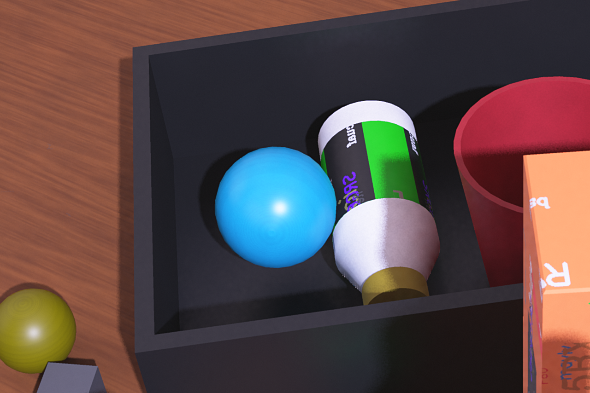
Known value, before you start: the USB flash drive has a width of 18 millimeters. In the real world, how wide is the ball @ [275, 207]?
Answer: 56 millimeters
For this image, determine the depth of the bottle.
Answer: 651 millimeters
